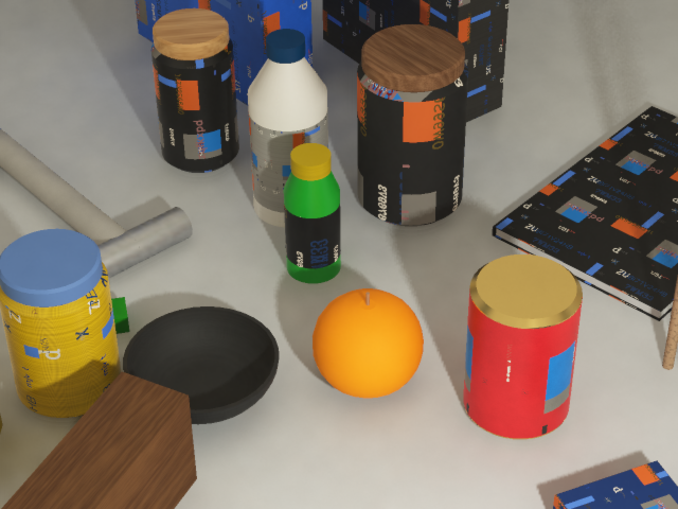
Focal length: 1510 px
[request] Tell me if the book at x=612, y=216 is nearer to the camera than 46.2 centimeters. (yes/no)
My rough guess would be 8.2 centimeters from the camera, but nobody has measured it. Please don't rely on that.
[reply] no
